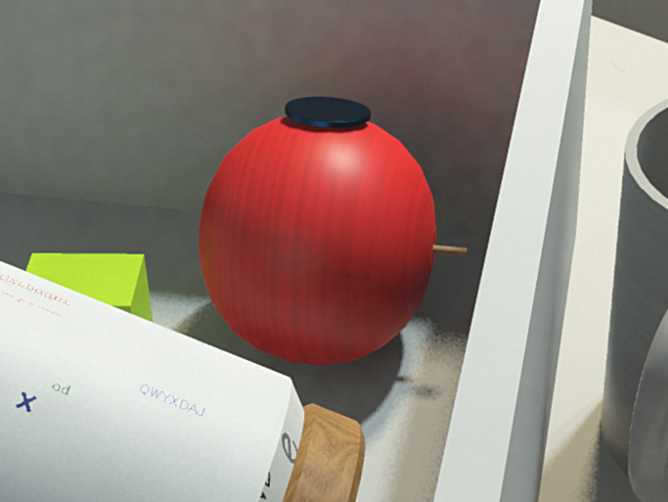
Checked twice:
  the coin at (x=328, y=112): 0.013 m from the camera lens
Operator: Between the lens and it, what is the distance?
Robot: About 0.468 m, going by the photo. Is 0.013 m a typo?
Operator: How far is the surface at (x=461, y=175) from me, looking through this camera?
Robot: Somewhere near 0.53 m.
